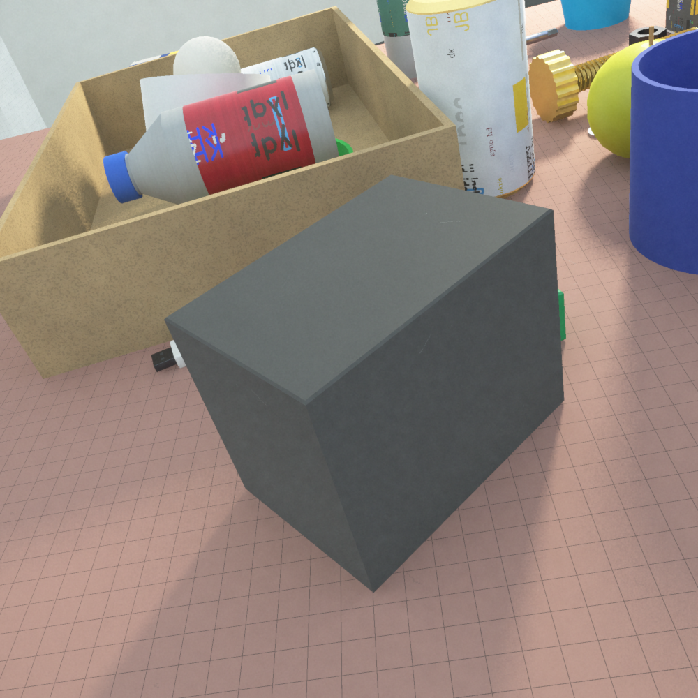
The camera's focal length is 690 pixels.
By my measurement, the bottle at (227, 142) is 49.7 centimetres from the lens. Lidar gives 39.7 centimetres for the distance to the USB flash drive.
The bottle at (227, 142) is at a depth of 49.7 centimetres.
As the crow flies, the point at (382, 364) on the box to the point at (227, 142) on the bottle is 31.2 centimetres.
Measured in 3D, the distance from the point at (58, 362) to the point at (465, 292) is 32.8 centimetres.
